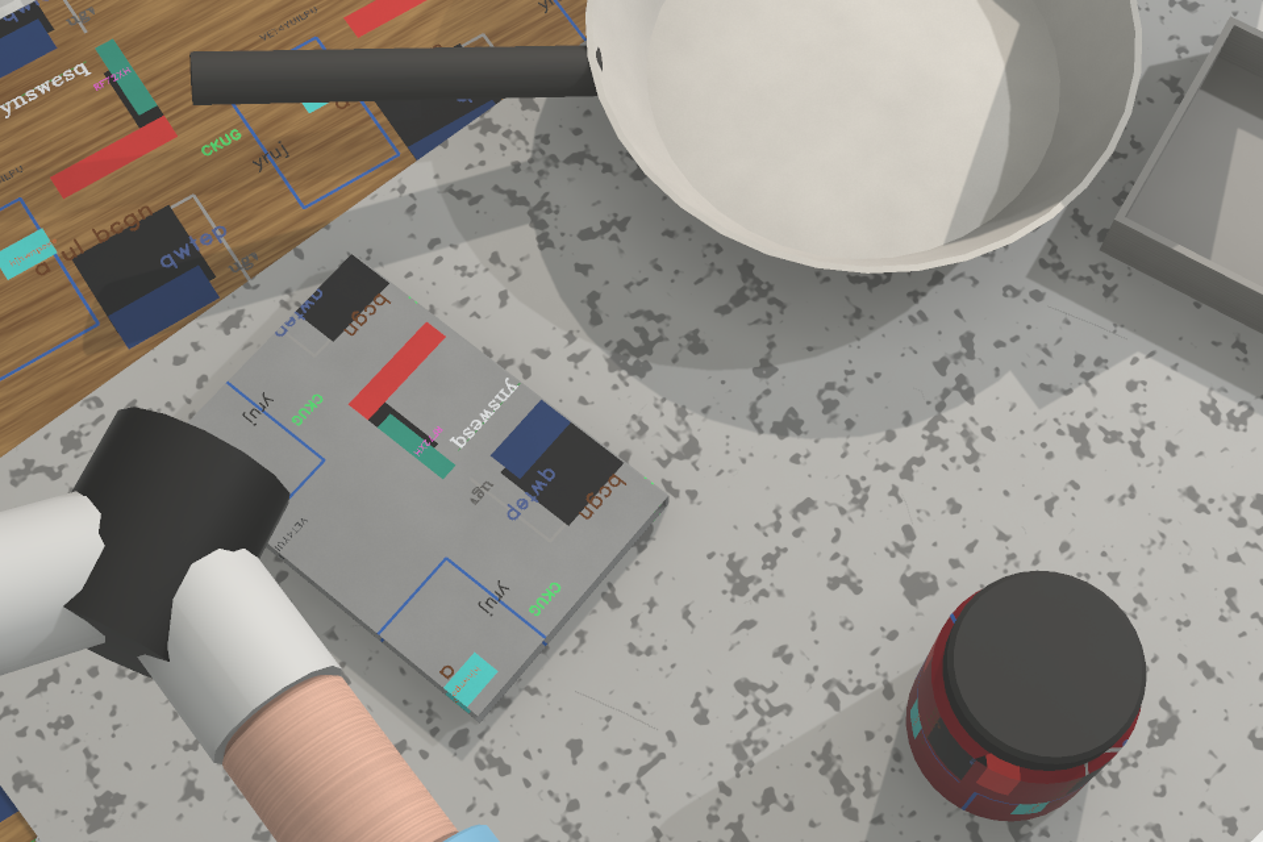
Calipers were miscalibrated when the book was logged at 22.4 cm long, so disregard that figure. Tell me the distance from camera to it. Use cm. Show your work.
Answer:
Real size ~ 17.5 cm
Edges: (259, 349), (575, 610)
Size in the image = sqrt((575 - 259)**2 + (610 - 349)**2) = 410 px
Focal length ~ 2020 px
Depth = focal length * real size / size in the image = 2020 * 17.5 / 410 = 86.2 cm
